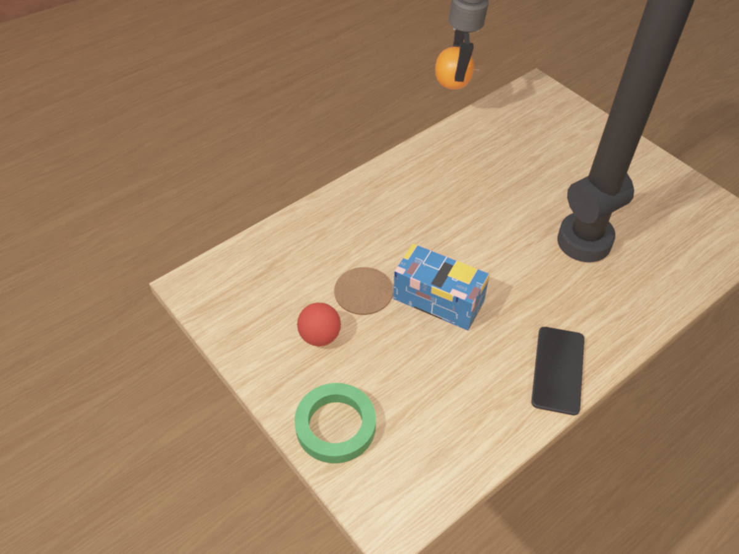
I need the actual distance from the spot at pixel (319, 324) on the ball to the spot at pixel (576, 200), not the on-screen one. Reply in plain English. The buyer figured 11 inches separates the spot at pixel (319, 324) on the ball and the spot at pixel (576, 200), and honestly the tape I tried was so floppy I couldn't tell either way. Straight-line distance, the spot at pixel (319, 324) on the ball to the spot at pixel (576, 200): 18 inches.
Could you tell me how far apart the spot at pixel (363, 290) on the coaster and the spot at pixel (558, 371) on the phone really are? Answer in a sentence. The spot at pixel (363, 290) on the coaster and the spot at pixel (558, 371) on the phone are 13 inches apart.
